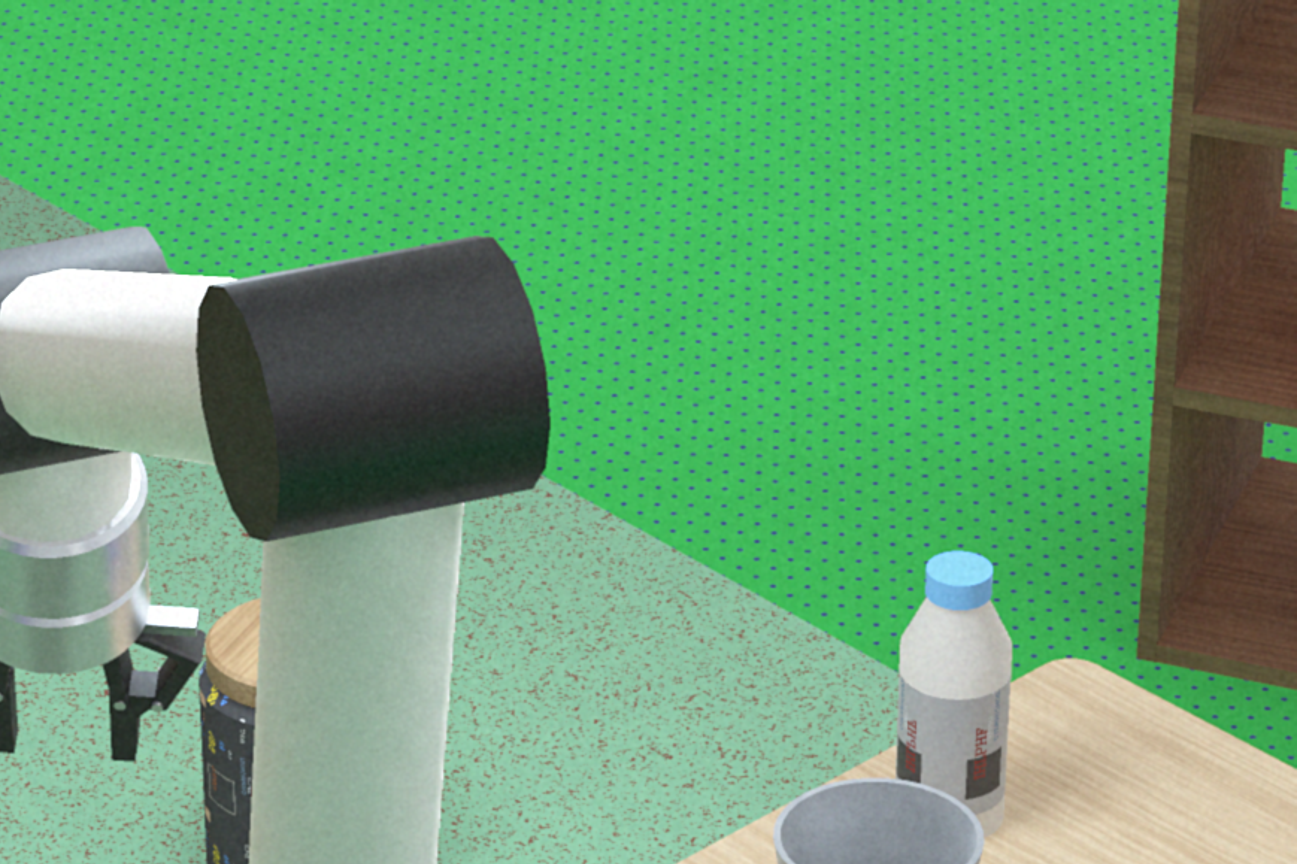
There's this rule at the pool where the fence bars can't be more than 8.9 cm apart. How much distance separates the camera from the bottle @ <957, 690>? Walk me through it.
Actual span ≈ 11.4 cm
Opposite edges: (949, 794), (960, 553)
Span in pixels = √((960 − 949)² + (794 − 553)²) = 241 px
Focal length ≈ 5730 px
Distance = focal length × actual span ÷ span in pixels = 5730 × 11.4 ÷ 241 = 271.0 cm
